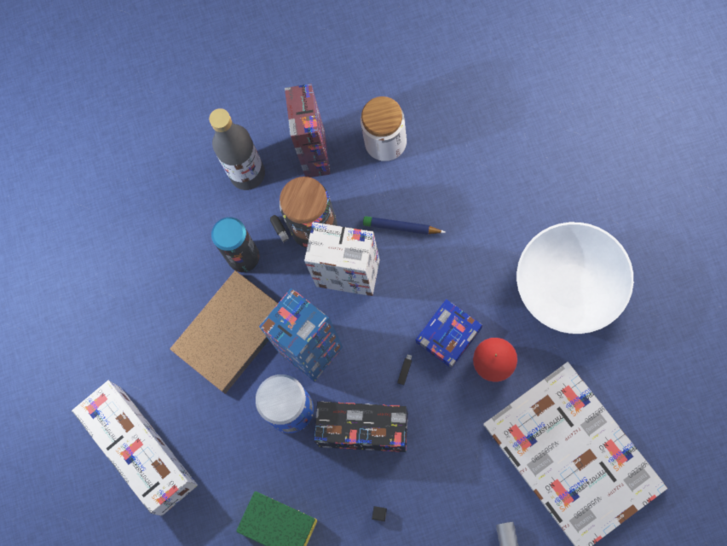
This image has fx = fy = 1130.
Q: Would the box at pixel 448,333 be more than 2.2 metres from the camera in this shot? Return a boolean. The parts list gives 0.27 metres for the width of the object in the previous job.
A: False.
